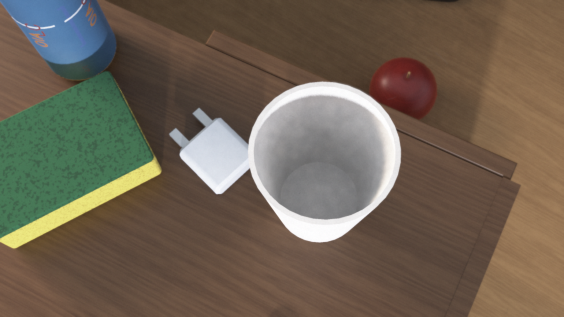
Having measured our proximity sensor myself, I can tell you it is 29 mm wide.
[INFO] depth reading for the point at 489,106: 761 mm.
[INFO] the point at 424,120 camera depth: 758 mm.
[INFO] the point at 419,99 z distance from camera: 702 mm.
